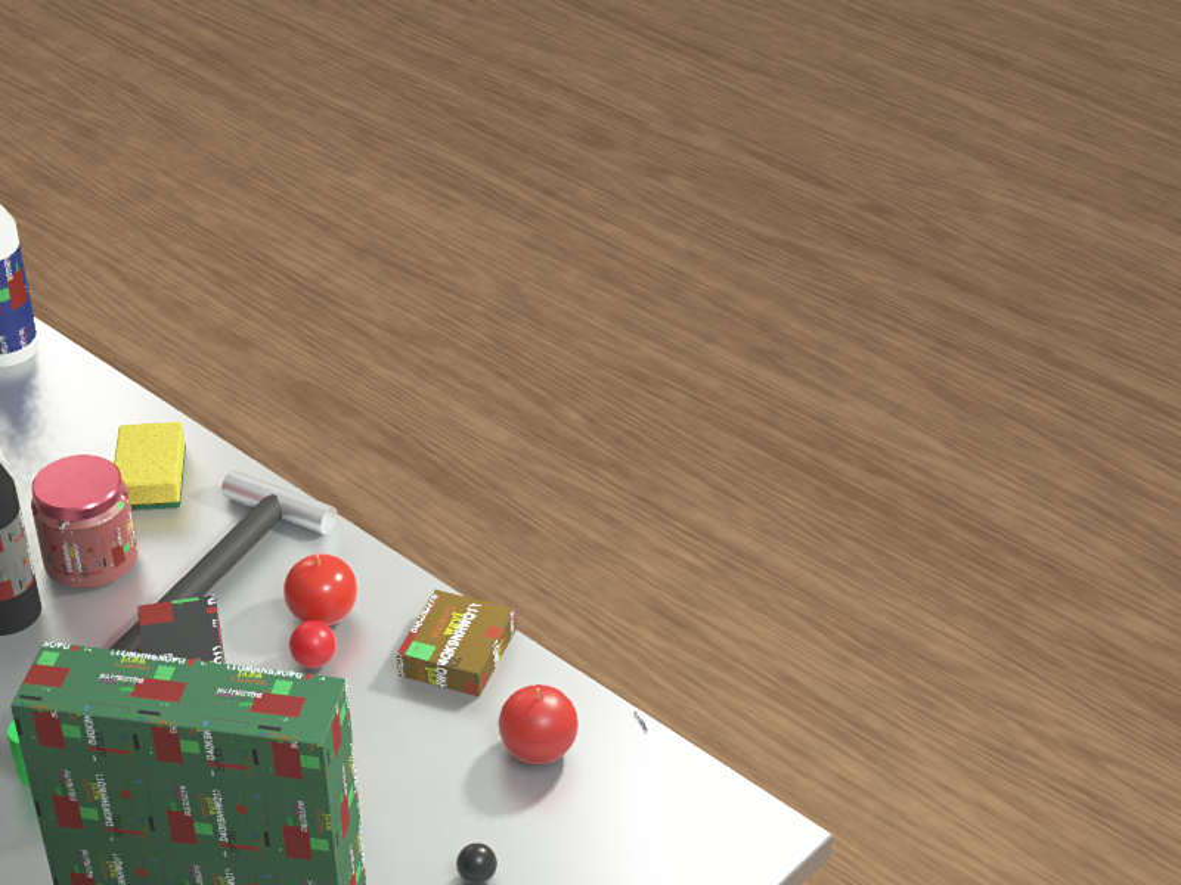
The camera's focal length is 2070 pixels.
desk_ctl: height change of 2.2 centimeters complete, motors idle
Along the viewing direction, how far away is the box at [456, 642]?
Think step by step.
Physical size ~ 8.0 cm
Edge pixels: (411, 630), (503, 654)
Size in the image = sqrt((503 - 411)**2 + (654 - 630)**2) = 95 px
Distance = focal length * physical size / size in the image = 2070 * 8.0 / 95 = 174.3 cm
